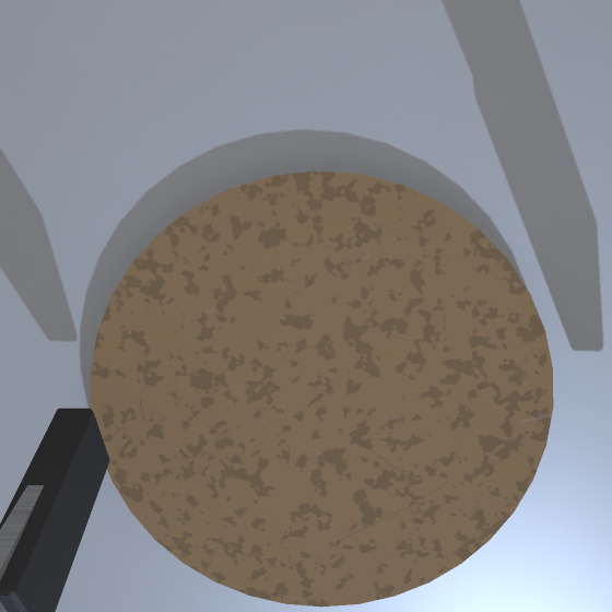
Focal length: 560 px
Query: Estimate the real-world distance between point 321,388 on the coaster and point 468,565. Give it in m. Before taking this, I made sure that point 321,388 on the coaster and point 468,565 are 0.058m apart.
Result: 0.058m
